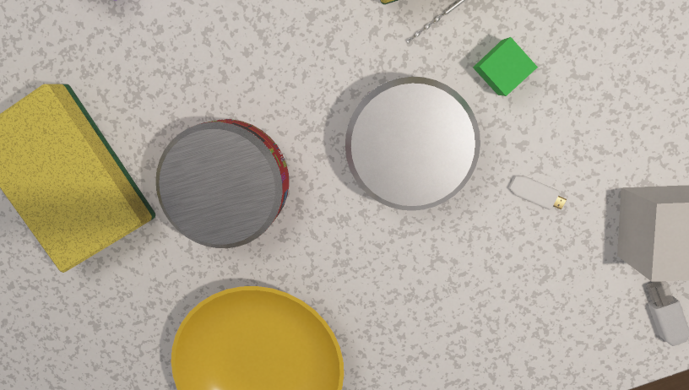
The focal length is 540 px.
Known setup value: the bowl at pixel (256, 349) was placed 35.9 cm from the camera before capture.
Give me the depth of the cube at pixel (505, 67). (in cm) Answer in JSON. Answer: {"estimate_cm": 29.3}
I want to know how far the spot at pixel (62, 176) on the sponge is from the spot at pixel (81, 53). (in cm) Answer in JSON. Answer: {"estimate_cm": 7.6}
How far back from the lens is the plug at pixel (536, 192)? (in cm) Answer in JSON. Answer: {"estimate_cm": 32.3}
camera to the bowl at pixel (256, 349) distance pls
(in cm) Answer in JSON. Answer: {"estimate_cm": 35.9}
